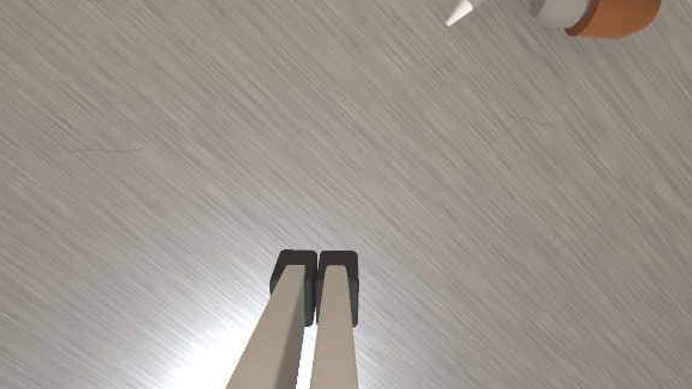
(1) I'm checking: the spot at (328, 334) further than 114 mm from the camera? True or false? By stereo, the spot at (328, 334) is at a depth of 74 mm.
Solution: False.
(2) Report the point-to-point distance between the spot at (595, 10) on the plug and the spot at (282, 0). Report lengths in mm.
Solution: 98 mm.
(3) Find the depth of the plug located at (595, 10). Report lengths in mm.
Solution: 122 mm.
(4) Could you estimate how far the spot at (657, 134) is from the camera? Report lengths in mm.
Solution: 153 mm.
